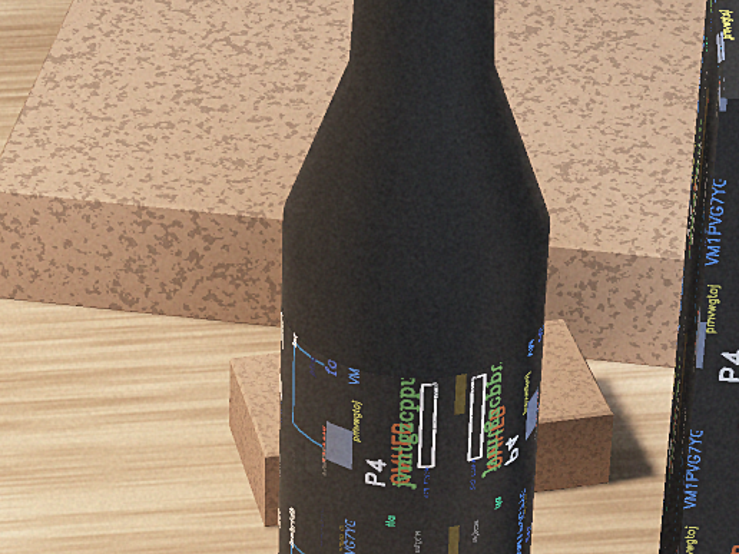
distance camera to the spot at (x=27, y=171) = 96.5 centimetres.
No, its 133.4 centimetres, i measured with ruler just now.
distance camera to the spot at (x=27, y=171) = 133.4 centimetres.
